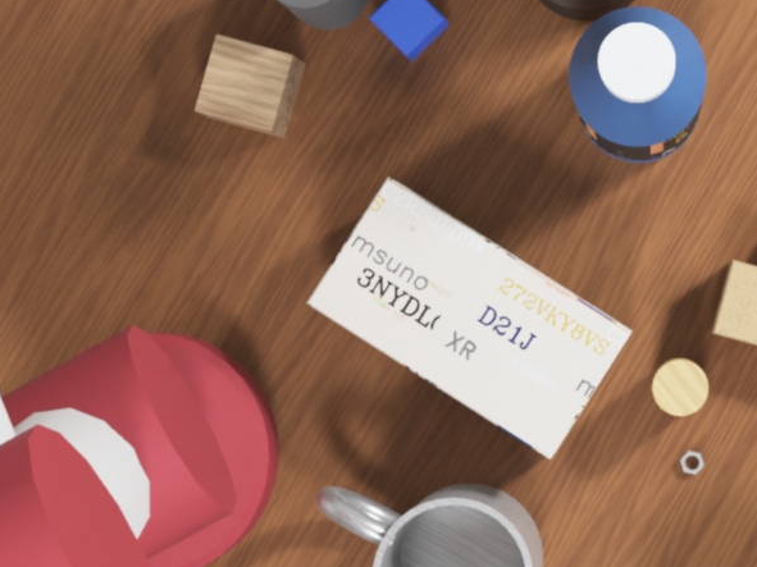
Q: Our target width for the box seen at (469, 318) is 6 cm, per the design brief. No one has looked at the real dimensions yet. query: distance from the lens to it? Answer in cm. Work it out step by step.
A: Real size ≈ 6.3 cm
Endpoints: (429, 380), (509, 254)
Apparent size = √((509 − 429)² + (380 − 254)²) = 149 px
Focal length ≈ 2240 px
Distance = focal length × real size ÷ apparent size = 2240 × 6.3 ÷ 149 = 94.7 cm
